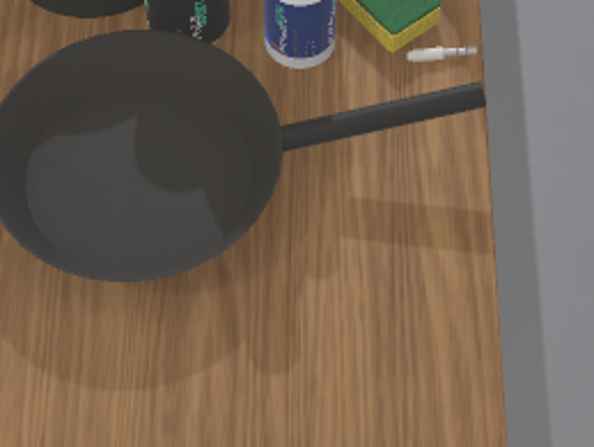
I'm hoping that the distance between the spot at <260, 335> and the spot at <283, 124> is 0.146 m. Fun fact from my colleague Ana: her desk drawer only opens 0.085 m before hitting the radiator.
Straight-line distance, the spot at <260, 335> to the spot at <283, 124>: 0.176 m.
